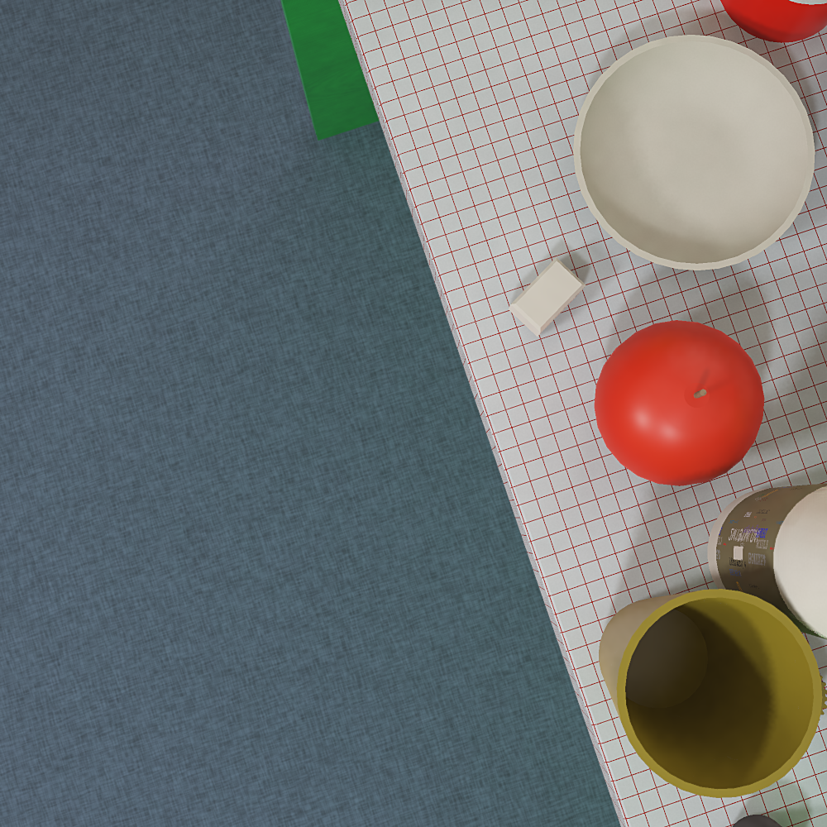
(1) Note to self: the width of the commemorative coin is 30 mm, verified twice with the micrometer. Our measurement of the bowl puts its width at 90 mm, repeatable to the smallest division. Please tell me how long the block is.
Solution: About 26 mm
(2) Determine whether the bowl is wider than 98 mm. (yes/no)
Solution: No
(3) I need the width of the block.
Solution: About 16 mm
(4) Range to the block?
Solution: About 432 mm
